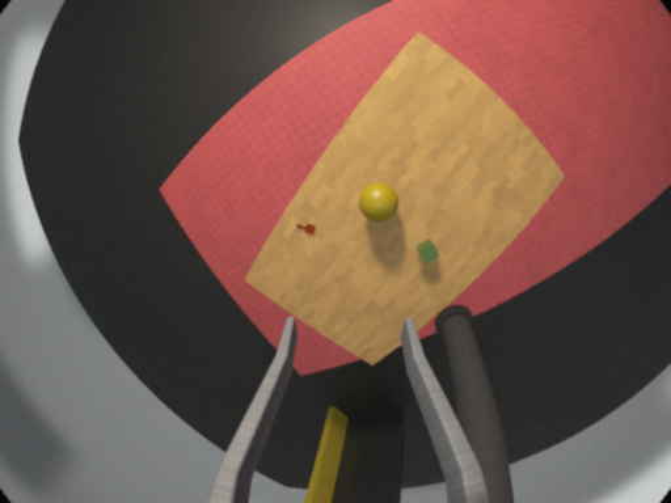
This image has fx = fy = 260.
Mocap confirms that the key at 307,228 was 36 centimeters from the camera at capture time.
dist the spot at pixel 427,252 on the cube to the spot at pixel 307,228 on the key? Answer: around 17 centimeters
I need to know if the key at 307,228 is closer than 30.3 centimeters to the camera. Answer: no
